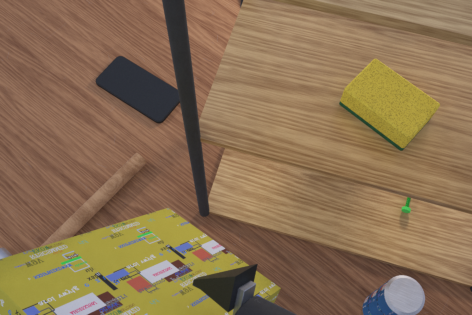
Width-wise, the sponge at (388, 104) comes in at 10 centimetres.
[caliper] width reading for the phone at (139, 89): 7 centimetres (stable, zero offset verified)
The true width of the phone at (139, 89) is 7 centimetres.
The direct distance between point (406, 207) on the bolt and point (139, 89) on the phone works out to 48 centimetres.
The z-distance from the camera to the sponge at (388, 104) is 55 centimetres.
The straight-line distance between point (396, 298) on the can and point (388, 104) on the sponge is 24 centimetres.
